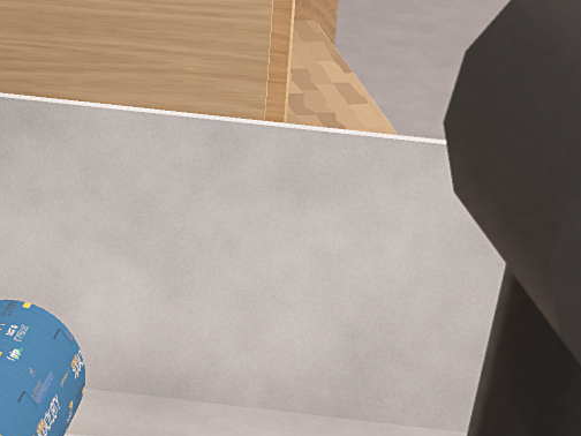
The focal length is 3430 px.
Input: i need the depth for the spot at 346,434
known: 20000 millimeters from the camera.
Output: That 20000 millimeters doesn't fit this picture. I'd estimate 1323 millimeters.
